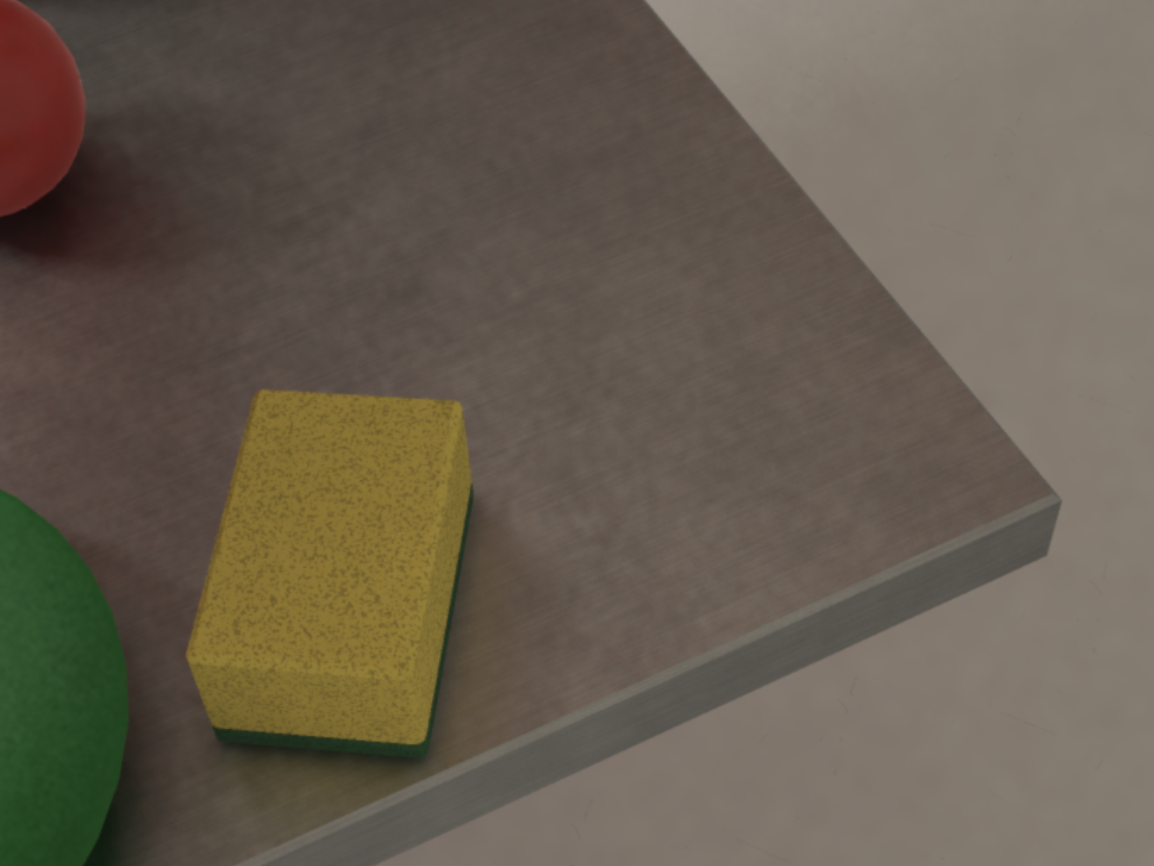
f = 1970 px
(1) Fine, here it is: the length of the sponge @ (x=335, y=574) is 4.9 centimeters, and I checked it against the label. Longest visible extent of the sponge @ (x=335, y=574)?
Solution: 4.9 centimeters
